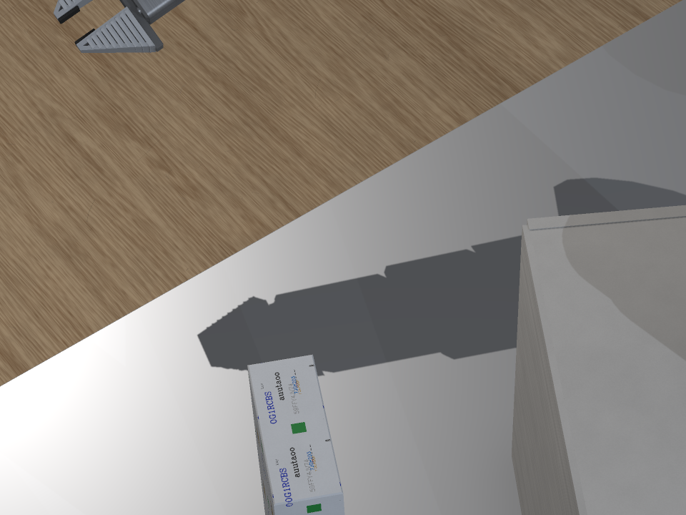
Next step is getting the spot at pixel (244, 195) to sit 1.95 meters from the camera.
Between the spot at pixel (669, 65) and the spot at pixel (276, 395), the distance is 0.57 meters.
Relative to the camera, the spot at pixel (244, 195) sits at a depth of 2.44 meters.
